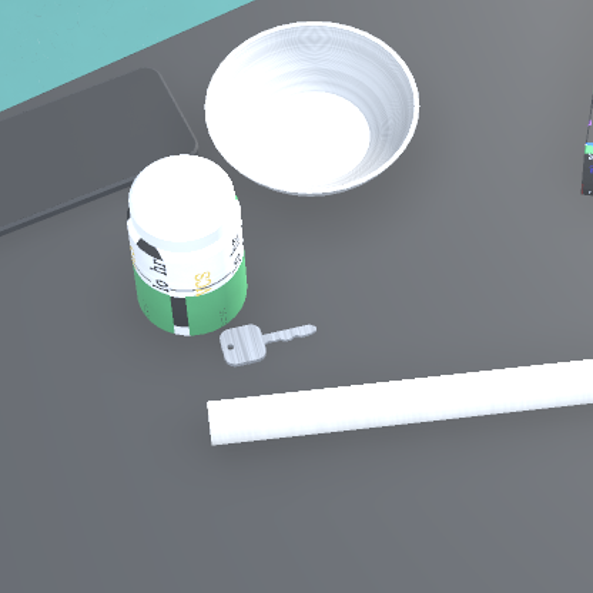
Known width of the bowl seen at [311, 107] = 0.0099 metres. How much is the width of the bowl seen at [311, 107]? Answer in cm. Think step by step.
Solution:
0.0099 metres can't be right, so I'll go by the picture.
Distance ≈ 174.6 cm
Opposite edges: (205, 109), (418, 109)
Size in the image = 418 − 205 = 213 px
Focal length ≈ 2900 px
Real size = distance × size in the image / focal length = 174.6 × 213 / 2900 = 12.8 cm
